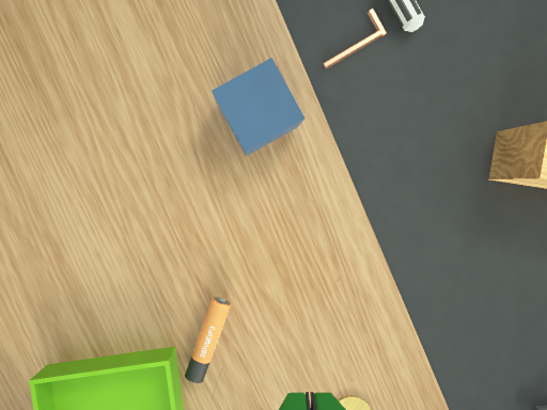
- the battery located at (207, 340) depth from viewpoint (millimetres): 218
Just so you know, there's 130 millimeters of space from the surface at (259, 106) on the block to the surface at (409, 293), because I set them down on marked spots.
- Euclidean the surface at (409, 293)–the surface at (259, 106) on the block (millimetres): 130
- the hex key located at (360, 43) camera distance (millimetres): 221
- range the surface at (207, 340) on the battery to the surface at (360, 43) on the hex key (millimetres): 173
